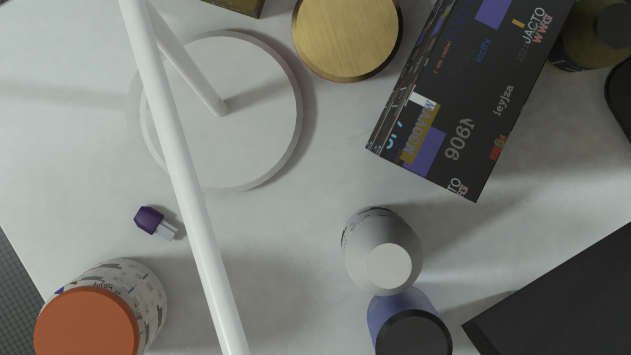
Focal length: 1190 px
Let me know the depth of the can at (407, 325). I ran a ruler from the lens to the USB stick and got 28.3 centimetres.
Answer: 80.9 centimetres.
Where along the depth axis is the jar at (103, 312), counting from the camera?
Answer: 79.4 centimetres.
